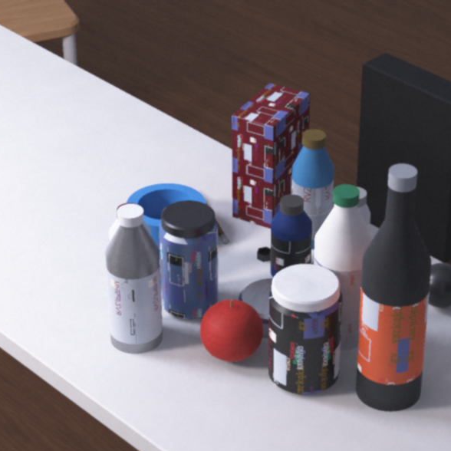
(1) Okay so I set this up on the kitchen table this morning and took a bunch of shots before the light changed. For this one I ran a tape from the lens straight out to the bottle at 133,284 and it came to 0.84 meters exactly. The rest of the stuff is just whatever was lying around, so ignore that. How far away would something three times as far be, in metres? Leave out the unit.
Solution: 2.52
